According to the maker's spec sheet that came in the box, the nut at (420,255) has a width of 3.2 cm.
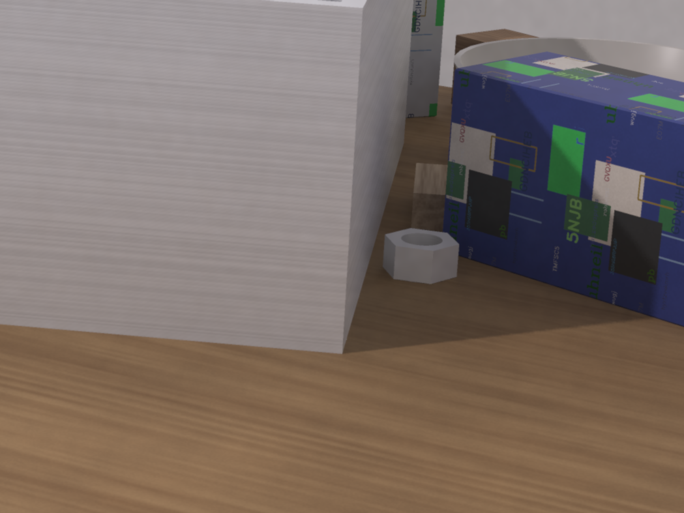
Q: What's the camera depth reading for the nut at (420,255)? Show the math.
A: Physical size: about 3.2 cm (as stated)
Edge pixels: (383, 253), (457, 259)
Size in the image = sqrt((457 - 383)^2 + (259 - 253)^2) = 74 px
Focal length: about 1950 px
Distance from the camera = focal length * physical size / size in the image = 1950 * 3.2 / 74 = 84.3 cm
